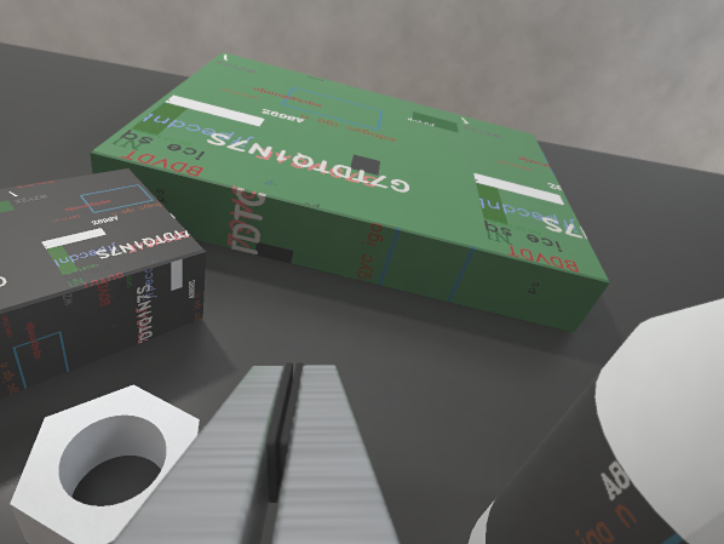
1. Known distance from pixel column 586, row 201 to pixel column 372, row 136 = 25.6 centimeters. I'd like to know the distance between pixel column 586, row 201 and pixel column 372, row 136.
25.6 centimeters
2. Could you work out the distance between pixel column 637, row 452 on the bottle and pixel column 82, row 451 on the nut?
~18.1 centimeters
